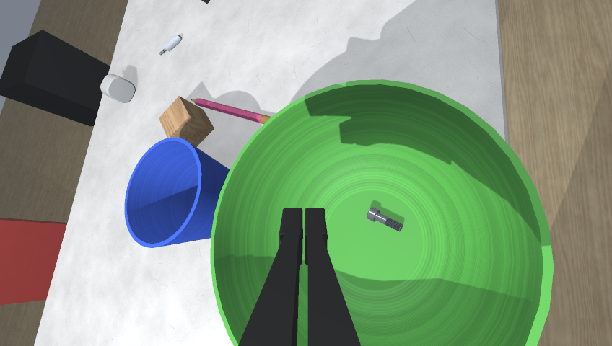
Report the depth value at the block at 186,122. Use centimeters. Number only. 29
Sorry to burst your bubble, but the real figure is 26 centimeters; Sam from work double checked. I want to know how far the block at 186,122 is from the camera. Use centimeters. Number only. 26
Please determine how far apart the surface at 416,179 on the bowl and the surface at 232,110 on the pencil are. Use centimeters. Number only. 17.6
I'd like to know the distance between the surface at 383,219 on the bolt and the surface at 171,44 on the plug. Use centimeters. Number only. 32.6
